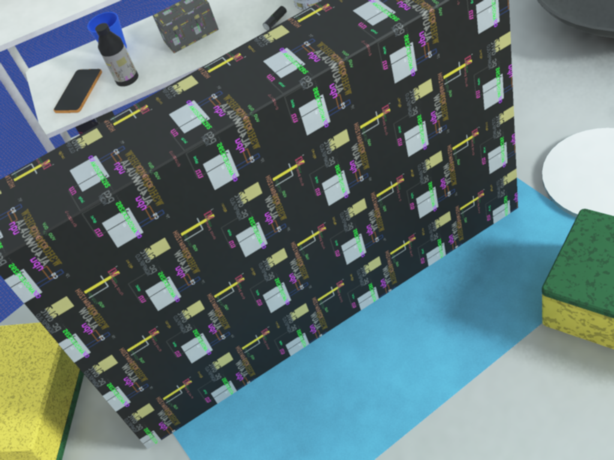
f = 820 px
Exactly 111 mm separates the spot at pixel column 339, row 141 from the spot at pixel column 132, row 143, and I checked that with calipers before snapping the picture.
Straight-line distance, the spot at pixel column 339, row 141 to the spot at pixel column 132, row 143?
111 mm
